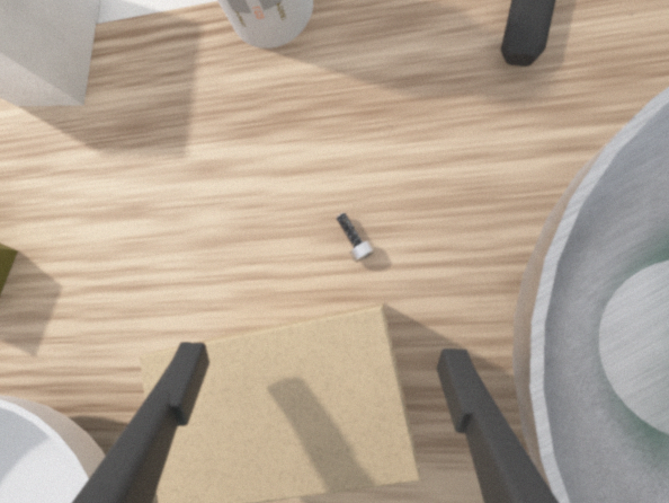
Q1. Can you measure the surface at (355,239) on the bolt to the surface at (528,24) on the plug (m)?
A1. About 0.126 metres.

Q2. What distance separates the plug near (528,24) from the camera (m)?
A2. About 0.167 metres.

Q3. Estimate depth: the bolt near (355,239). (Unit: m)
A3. About 0.171 metres.

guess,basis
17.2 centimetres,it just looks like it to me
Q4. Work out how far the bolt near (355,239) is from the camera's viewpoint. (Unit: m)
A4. About 0.171 metres.

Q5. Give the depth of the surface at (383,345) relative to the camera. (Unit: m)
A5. About 0.113 metres.

